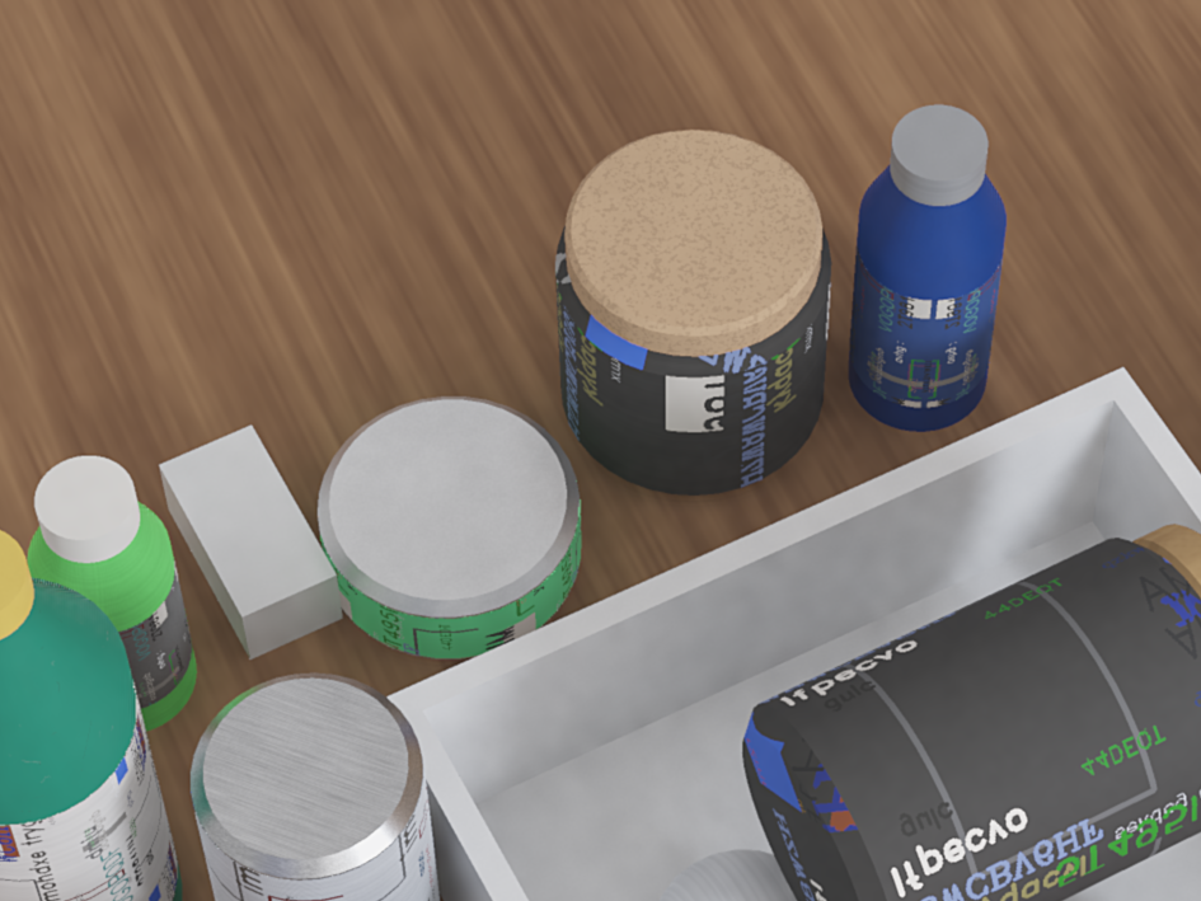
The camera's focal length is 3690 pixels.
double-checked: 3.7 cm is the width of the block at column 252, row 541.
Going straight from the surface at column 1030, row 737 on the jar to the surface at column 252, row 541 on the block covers 29.2 cm.
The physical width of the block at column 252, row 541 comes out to 3.7 cm.
